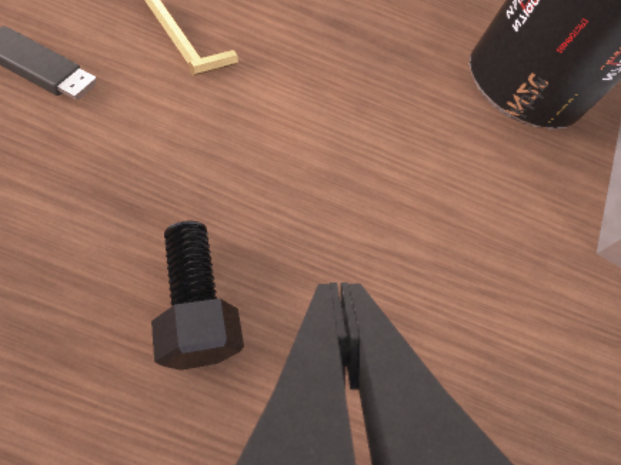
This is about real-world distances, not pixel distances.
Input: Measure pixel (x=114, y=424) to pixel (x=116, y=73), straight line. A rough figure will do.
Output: 6 inches
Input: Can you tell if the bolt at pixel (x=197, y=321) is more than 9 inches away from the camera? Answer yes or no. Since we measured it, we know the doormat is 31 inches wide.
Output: No
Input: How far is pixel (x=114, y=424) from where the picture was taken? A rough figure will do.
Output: 6 inches
